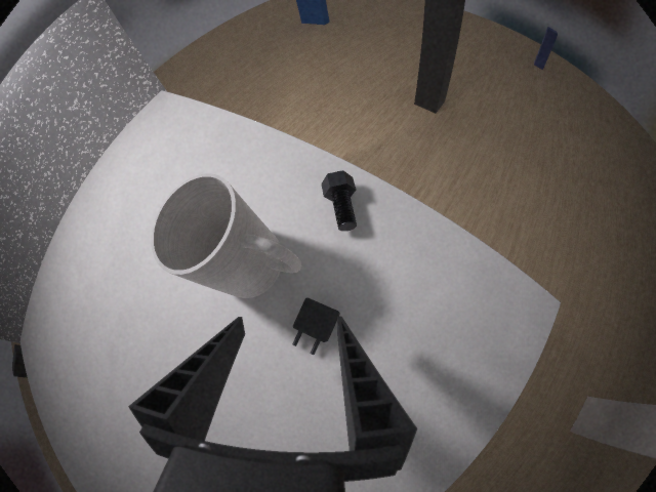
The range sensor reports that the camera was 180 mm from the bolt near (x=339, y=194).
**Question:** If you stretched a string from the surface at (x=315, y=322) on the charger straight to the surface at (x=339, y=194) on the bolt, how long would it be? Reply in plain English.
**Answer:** 94 mm

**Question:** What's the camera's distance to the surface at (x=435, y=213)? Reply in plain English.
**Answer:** The camera is 182 mm from the surface at (x=435, y=213).

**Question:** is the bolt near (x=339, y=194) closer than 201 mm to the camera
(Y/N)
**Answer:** Y

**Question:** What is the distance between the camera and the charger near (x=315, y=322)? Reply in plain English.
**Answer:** It's 156 mm away.

